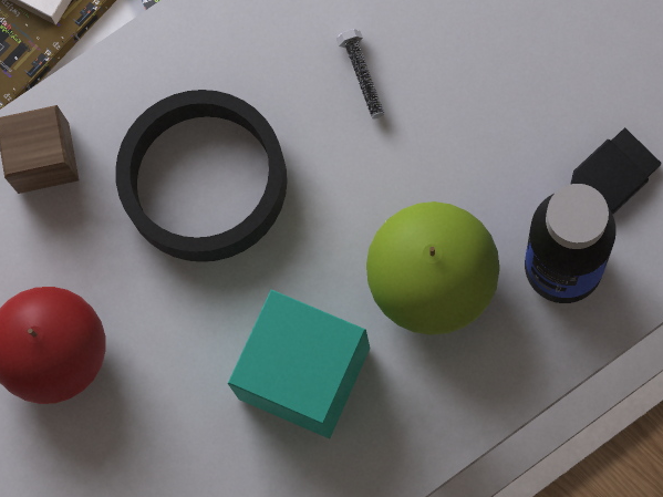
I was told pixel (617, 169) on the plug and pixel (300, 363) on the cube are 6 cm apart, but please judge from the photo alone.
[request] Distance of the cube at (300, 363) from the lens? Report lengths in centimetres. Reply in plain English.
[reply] I'd say 93.7 cm.
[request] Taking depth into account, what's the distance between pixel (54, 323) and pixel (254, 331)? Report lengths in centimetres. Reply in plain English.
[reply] It's about 10.3 cm.
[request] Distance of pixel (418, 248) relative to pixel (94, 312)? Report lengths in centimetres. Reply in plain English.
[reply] About 17.7 cm, straight-line.
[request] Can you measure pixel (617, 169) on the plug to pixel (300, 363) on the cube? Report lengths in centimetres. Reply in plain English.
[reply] My estimate is 21 cm.
